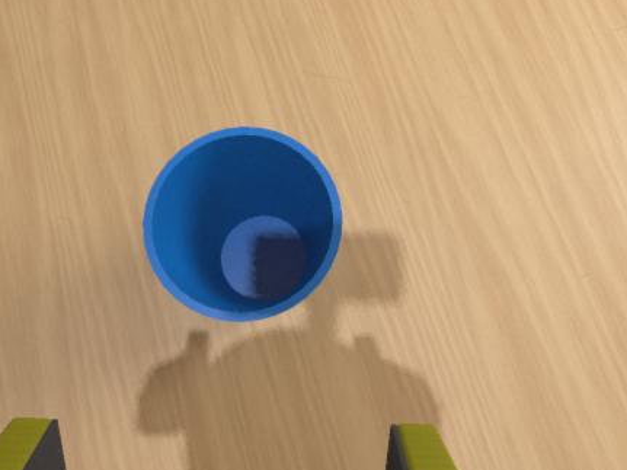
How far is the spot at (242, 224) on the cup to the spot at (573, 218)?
6.2 inches
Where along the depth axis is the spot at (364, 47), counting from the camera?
10.7 inches
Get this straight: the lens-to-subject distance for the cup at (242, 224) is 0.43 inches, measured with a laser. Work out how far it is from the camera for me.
Roughly 9.8 inches. The 0.43 inches figure must have the wrong number or unit.
